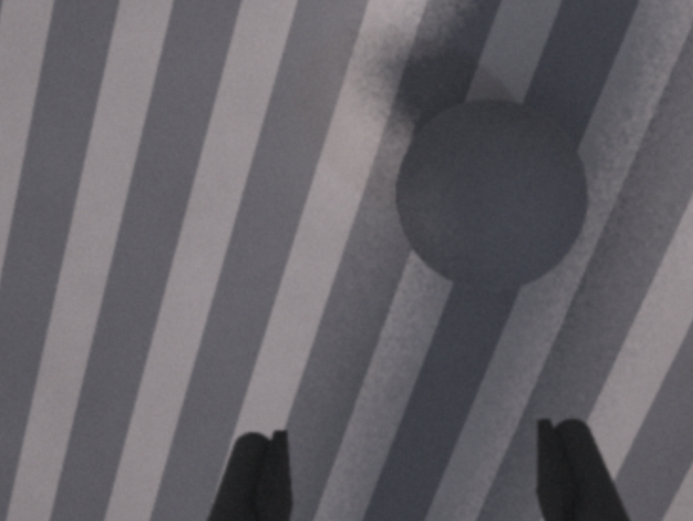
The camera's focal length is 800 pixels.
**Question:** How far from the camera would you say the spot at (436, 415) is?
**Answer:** Somewhere near 353mm.

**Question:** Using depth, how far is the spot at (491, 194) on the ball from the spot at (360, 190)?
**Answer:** 87mm

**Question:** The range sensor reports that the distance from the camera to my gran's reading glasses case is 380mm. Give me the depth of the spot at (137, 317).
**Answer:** The spot at (137, 317) sits about 366mm away.

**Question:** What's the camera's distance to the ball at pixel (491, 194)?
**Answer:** It's 245mm away.

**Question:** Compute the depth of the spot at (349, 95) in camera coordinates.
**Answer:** Its depth is about 310mm.

